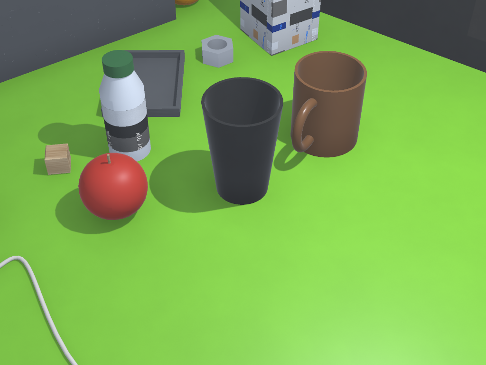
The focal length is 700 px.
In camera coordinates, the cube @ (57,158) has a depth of 72.3 cm.
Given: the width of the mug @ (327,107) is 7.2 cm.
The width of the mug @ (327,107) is 7.2 cm.
